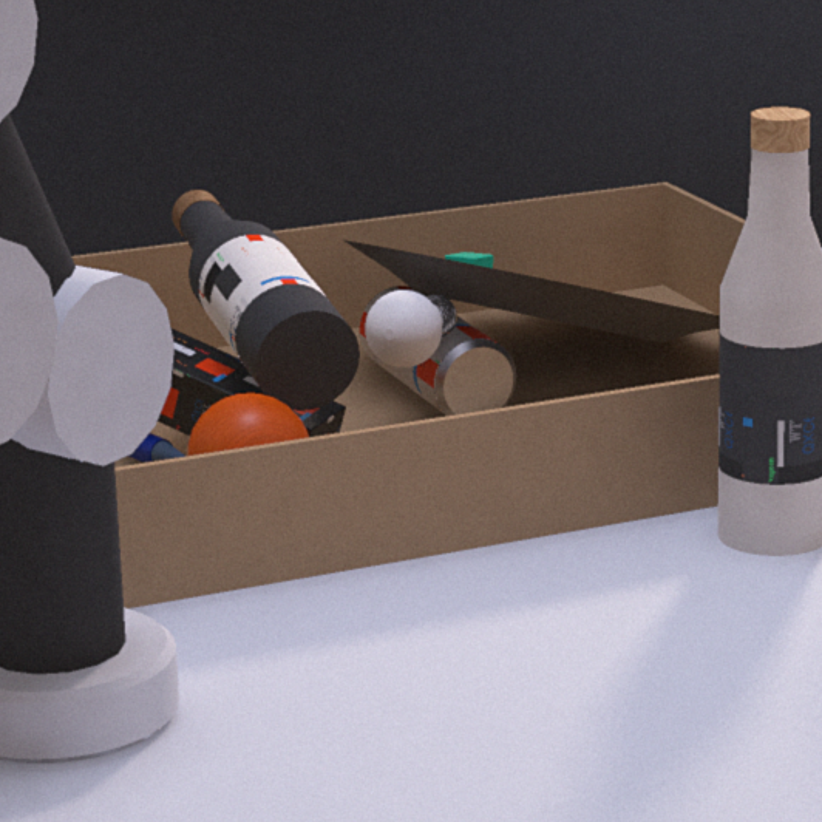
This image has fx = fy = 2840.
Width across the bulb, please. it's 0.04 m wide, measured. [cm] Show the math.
True span ≈ 4.0 cm (given)
So the width is 4.0 cm.
